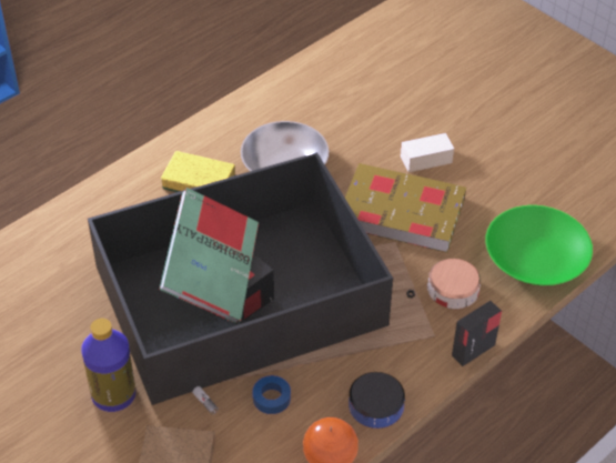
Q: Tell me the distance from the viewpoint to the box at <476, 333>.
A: 1.91 metres.
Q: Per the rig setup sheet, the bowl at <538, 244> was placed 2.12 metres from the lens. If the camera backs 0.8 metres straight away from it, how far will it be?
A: Going by the figure you gave, it's 2.92 metres.
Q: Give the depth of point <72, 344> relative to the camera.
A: 1.98 metres.
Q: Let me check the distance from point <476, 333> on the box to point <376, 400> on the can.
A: It comes to 0.19 metres.
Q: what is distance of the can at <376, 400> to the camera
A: Depth: 1.87 metres.
